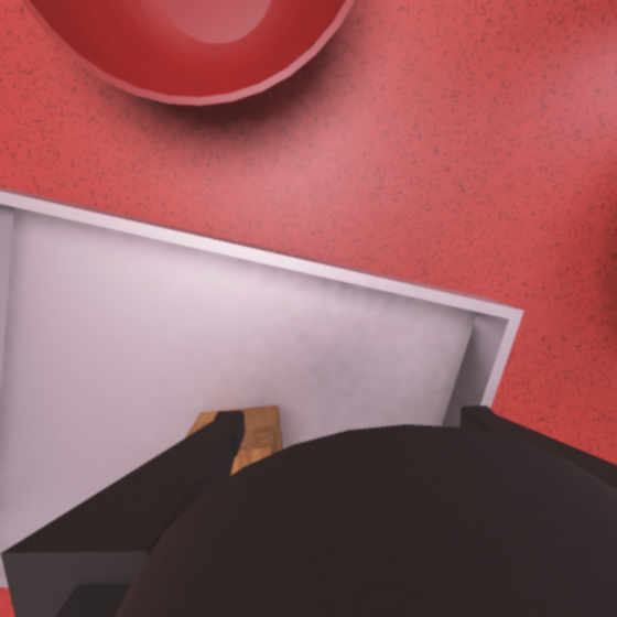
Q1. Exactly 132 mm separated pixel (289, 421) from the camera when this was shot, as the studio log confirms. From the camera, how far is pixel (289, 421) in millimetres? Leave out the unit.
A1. 132

